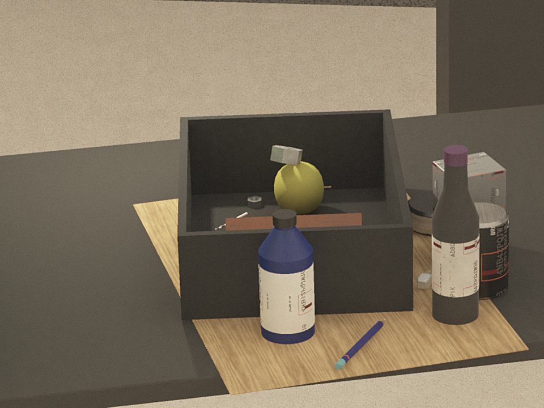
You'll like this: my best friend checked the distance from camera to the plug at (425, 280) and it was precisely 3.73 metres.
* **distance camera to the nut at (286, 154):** 3.93 metres
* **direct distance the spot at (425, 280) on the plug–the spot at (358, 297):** 0.13 metres
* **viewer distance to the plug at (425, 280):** 3.73 metres
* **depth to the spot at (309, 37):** 7.6 metres
